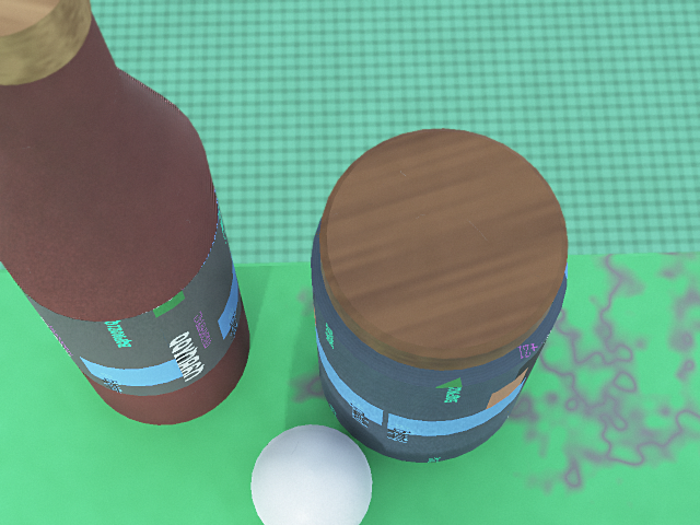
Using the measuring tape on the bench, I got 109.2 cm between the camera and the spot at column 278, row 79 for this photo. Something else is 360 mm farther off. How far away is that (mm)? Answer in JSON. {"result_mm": 1452}
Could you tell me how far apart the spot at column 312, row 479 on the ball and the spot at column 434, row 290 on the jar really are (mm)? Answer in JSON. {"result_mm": 75}
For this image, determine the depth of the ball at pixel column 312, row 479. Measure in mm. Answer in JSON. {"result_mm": 304}
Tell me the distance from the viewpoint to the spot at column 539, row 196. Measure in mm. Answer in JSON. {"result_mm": 260}
